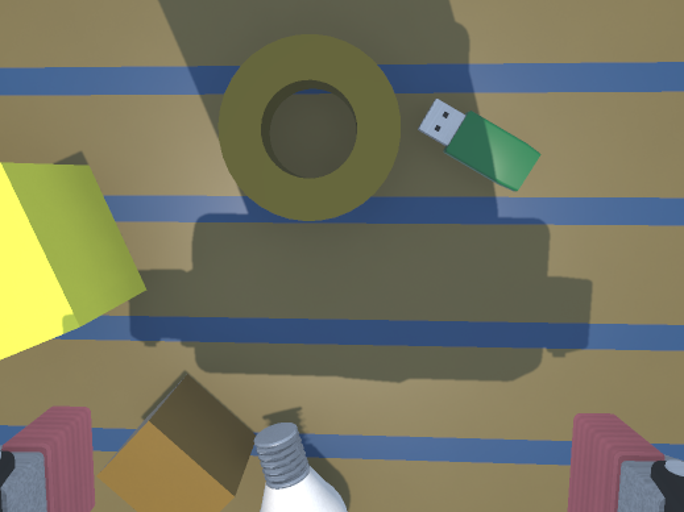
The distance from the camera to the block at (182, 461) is 17.3 cm.
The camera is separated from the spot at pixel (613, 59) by 19.1 cm.
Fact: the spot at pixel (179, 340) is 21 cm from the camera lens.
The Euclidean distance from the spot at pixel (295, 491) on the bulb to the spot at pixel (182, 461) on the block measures 4.3 cm.
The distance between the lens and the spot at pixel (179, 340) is 21 cm.
